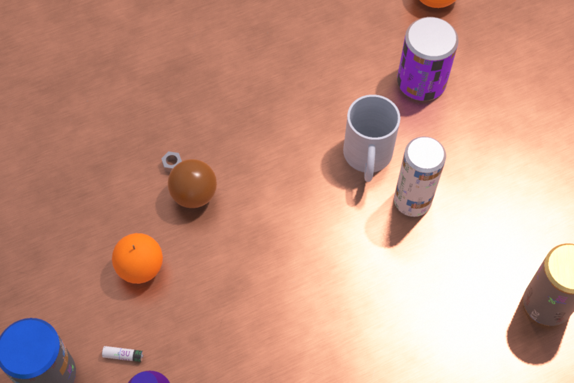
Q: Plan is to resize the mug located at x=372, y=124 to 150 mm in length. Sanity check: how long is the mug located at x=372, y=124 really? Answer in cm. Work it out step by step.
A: Depth: about 131.5 cm
Opposite edges: (362, 171), (378, 95)
Size in pixels = sqrt((378 - 362)^2 + (171 - 95)^2) = 78 px
Focal length: about 950 px
Physical size = depth * size in pixels / focal length = 131.5 * 78 / 950 = 10.8 cm
